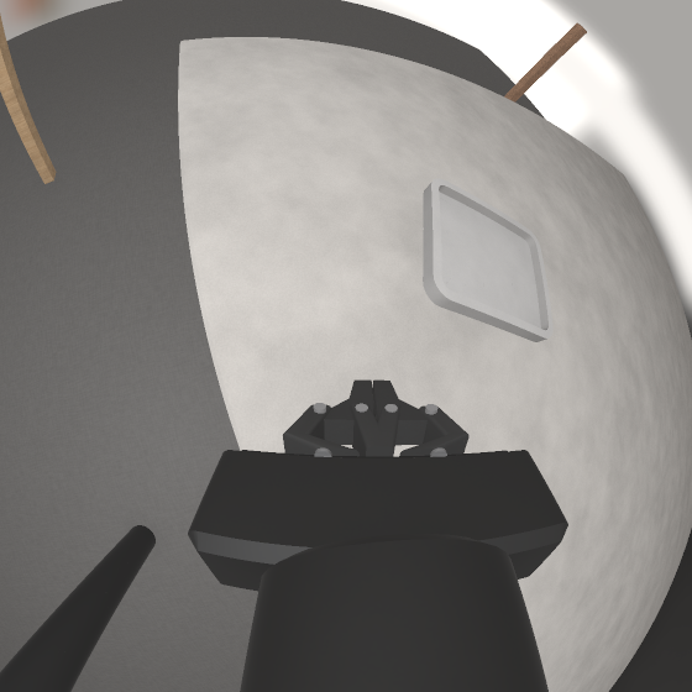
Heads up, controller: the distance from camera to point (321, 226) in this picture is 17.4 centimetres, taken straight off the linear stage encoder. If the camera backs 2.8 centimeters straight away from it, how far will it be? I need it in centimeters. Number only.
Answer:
20.2
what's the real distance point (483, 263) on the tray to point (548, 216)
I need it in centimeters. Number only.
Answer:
17.6
